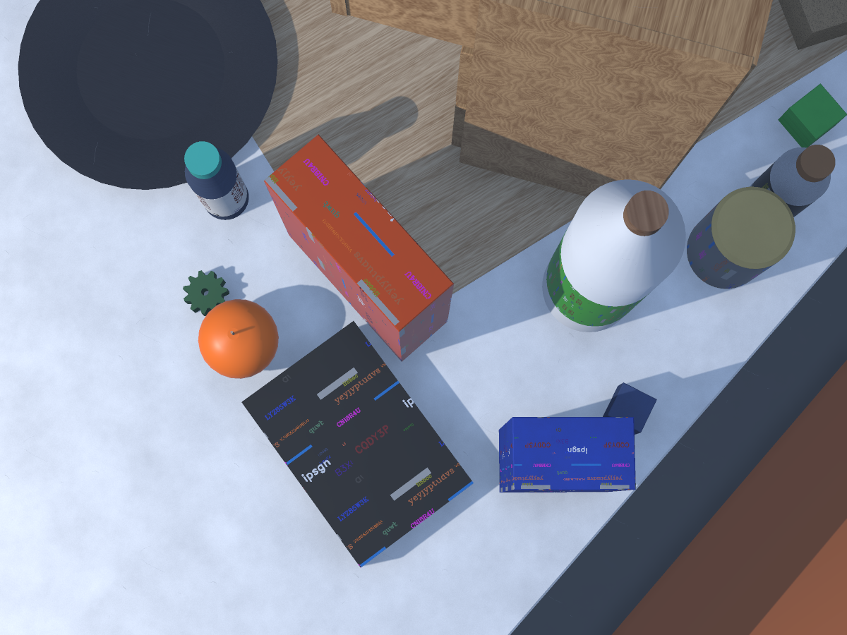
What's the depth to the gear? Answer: 117.9 centimeters, roughly.
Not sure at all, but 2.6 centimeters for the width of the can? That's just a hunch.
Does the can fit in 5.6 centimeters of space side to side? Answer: no
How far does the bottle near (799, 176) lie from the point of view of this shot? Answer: It's roughly 108.7 centimeters from the lens.
